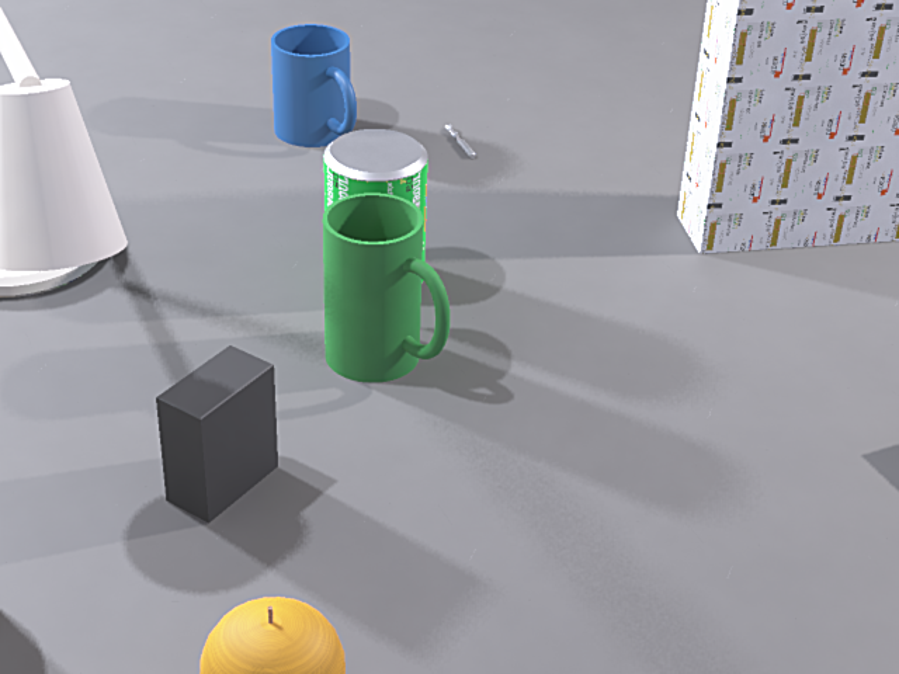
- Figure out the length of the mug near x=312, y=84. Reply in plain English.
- I'd put the mug near x=312, y=84 at 10.8 cm.
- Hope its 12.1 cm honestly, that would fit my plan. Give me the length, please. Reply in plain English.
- My estimate is 10.8 cm.
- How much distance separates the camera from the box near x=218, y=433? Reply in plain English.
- Maybe 86.9 cm.
